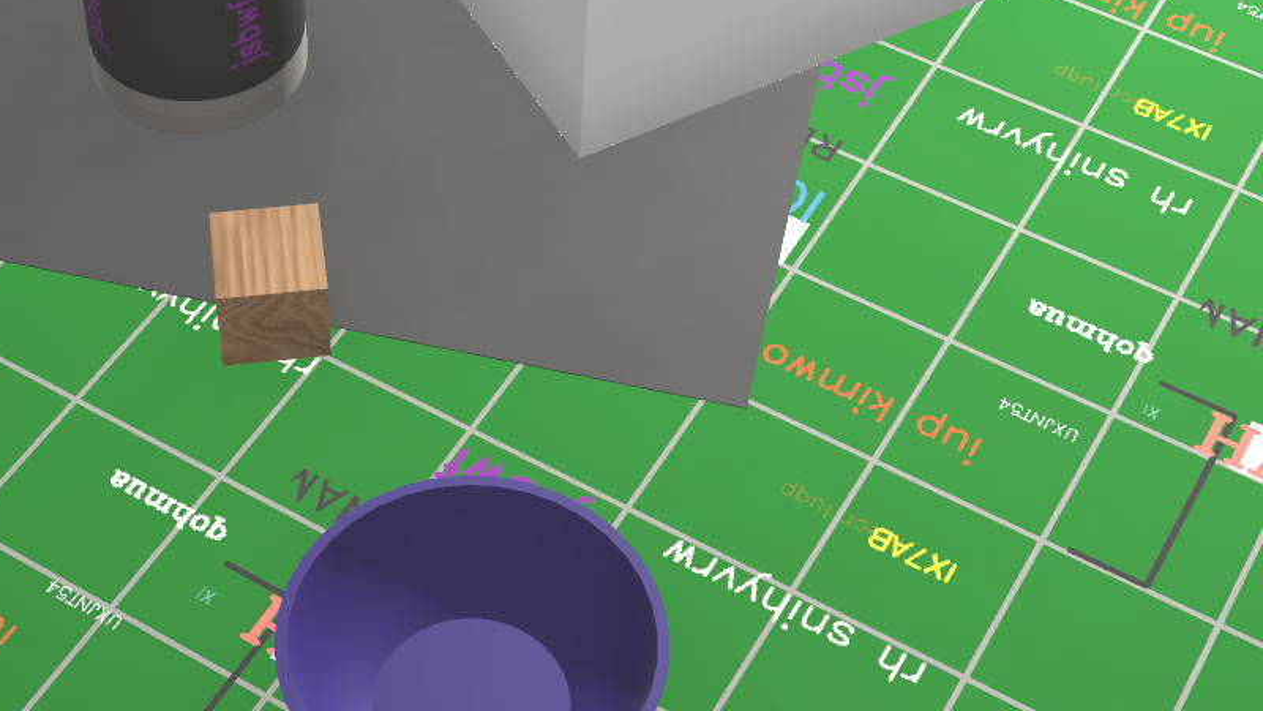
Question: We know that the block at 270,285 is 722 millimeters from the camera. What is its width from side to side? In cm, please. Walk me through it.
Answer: Distance from the camera = 72.2 cm (your figure)
Opposite edges: (215, 289), (326, 279)
Size in the image = sqrt((326 - 215)**2 + (289 - 279)**2) = 111 px
Focal length ~ 2630 px
Actual size = distance from the camera * size in the image / focal length = 72.2 * 111 / 2630 = 3.0 cm
